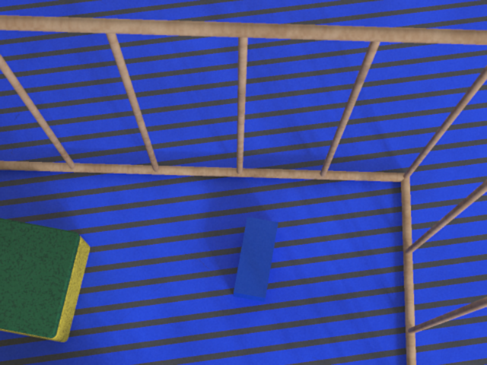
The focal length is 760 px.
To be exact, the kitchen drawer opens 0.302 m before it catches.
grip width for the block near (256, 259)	0.018 m
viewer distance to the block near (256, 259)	0.427 m
